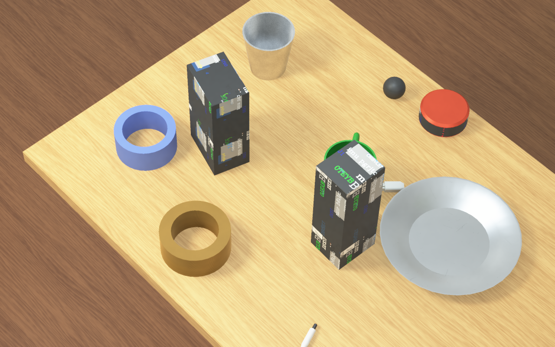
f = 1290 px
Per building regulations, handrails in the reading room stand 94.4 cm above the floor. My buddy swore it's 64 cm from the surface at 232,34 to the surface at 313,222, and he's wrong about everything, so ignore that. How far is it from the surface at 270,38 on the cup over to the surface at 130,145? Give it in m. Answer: 0.34
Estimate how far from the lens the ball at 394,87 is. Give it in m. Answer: 2.24
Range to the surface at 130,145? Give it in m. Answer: 2.14
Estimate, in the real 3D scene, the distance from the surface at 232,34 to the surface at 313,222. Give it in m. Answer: 0.48
